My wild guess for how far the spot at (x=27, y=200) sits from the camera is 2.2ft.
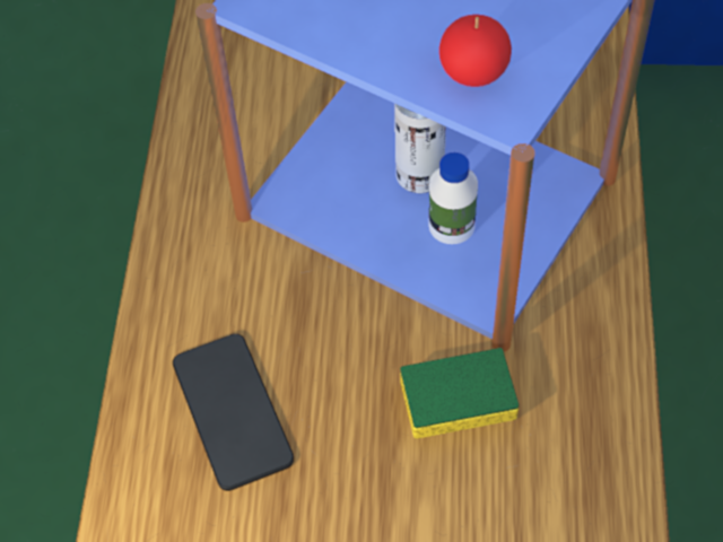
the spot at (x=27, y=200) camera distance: 8.5ft
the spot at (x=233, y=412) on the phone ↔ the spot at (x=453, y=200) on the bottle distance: 1ft
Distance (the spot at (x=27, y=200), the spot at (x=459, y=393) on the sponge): 5.1ft
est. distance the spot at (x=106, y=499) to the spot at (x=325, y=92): 1.8ft
